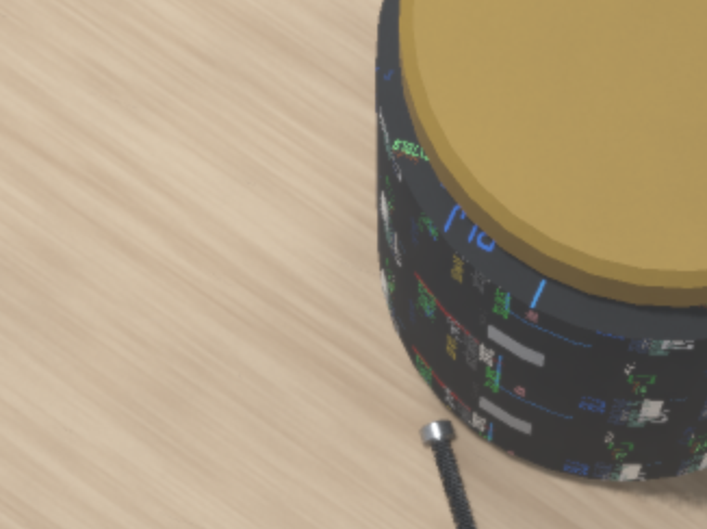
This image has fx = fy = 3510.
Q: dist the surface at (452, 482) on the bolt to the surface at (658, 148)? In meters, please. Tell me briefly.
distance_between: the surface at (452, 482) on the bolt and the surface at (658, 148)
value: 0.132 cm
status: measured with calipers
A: 0.132 cm can't be right. It looks like about 0.132 meters.
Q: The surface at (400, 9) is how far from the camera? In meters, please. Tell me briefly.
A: I'd say 0.517 meters.
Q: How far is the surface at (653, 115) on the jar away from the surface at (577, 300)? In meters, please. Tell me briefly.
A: About 0.031 meters apart.
